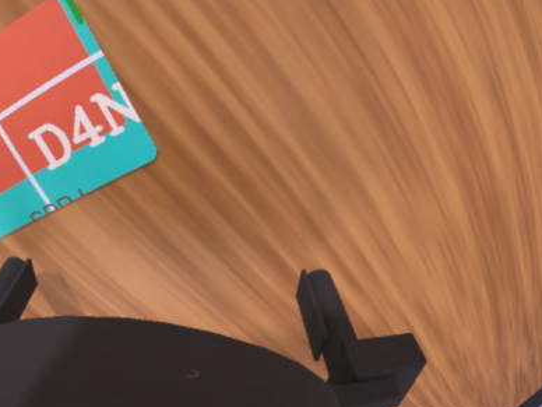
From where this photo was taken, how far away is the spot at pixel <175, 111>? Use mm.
98 mm
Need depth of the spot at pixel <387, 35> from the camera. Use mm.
100 mm
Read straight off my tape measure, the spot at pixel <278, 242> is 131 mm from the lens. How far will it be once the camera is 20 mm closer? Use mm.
111 mm
